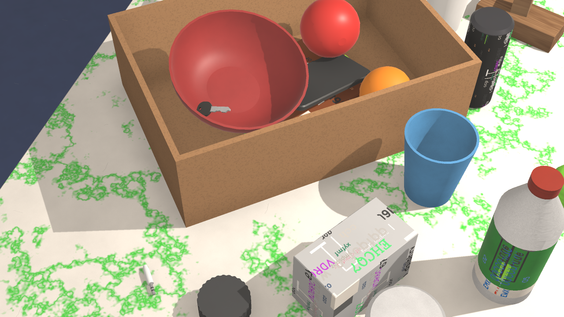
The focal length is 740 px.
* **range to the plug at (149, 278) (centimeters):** 81.4
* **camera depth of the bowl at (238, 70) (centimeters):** 94.1
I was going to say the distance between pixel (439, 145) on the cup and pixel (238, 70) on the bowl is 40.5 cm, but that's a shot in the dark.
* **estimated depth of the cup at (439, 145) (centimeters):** 89.1
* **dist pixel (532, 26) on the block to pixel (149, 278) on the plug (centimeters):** 64.1
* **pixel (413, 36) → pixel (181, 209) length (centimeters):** 39.4
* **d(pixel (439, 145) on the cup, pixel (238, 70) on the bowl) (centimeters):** 26.6
